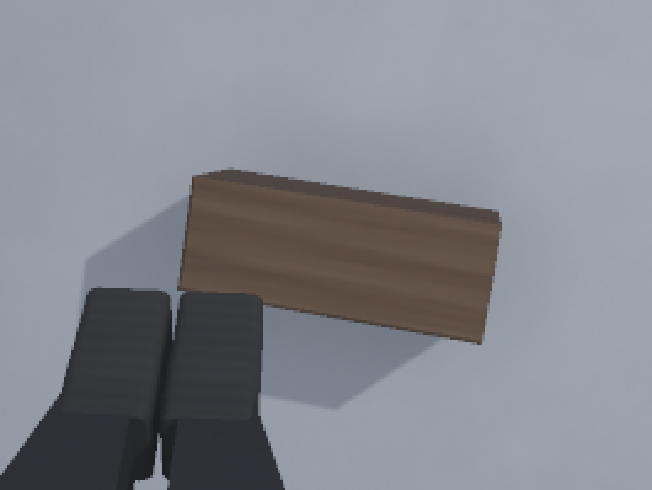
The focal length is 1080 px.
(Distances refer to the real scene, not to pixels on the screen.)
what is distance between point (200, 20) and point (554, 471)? 19.4 cm
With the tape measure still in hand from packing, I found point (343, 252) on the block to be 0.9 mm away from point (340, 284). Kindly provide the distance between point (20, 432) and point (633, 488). 21.6 cm
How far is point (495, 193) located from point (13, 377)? 18.6 cm
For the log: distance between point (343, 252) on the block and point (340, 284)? 0.9 mm can't be right. It looks like about 0.9 cm.
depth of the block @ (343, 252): 31.6 cm
